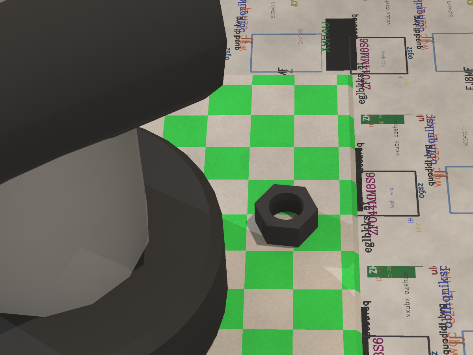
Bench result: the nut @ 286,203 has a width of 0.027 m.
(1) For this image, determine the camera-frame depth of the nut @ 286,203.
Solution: 0.554 m
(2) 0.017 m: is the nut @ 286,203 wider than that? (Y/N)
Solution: Y
